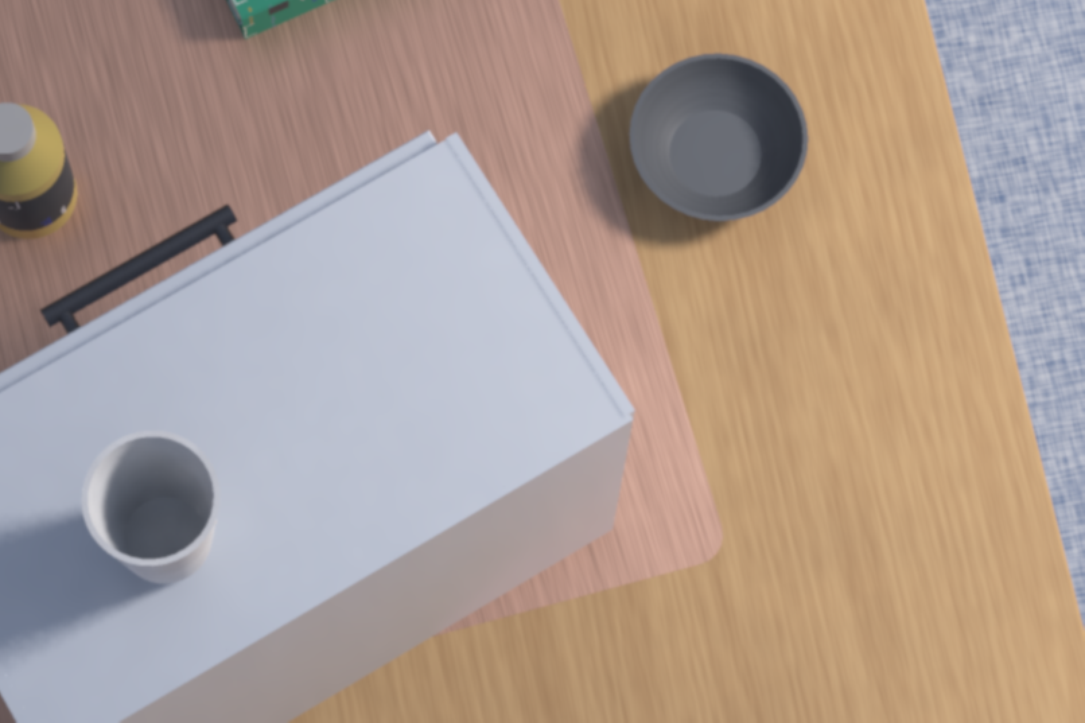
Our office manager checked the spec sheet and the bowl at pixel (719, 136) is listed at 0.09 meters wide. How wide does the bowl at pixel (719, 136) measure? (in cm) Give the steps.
Physical size ~ 9.0 cm (given)
So the width is 9.0 cm.
